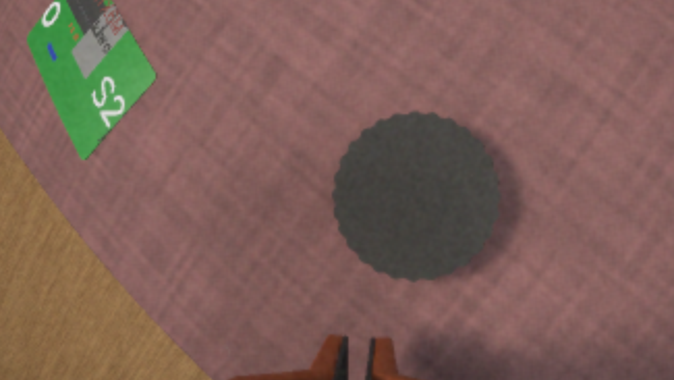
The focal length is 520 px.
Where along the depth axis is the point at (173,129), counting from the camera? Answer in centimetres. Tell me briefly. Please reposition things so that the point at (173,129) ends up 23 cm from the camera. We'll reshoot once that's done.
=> Approximately 20.2 cm.
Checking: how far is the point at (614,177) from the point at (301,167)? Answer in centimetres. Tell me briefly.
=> Close to 10.7 cm.
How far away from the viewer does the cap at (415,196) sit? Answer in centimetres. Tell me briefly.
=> Somewhere near 15.8 cm.
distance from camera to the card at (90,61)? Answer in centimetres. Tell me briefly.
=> Roughly 21.8 cm from the viewpoint.
